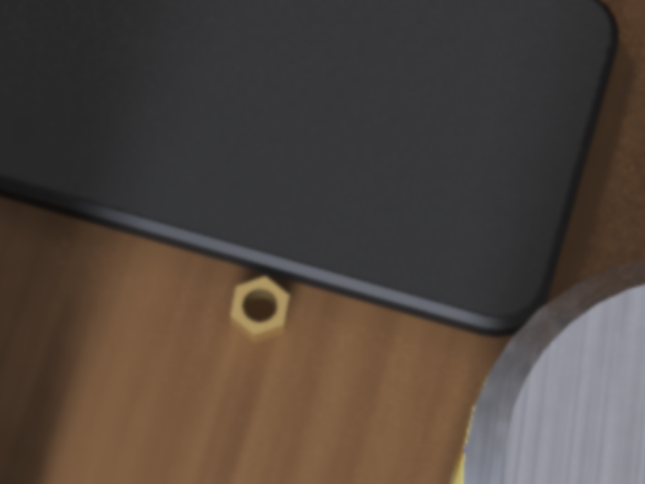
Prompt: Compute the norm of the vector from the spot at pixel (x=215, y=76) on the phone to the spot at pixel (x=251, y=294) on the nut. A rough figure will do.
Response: about 0.04 m

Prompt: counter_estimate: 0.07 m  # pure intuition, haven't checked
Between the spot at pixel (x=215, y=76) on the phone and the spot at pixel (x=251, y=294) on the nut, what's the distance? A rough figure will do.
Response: about 0.04 m

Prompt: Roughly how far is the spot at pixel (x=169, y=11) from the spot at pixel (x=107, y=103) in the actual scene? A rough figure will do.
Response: about 0.02 m

